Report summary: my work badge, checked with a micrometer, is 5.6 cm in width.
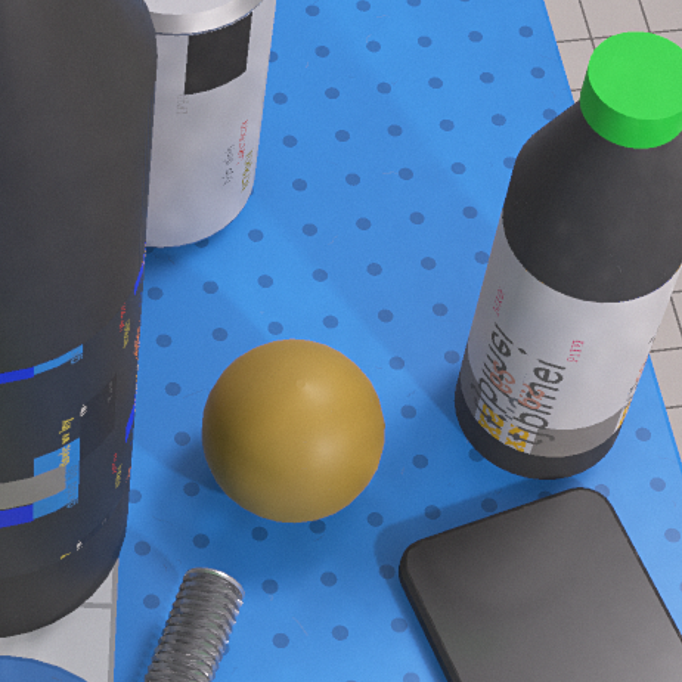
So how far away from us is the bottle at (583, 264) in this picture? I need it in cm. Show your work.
Real size: about 5.4 cm
Edges: (496, 230), (677, 279)
Apparent size = sqrt((677 - 496)^2 + (279 - 230)^2) = 188 px
Focal length: about 2650 px
Distance from the camera = focal length * real size / apparent size = 2650 * 5.4 / 188 = 76.1 cm
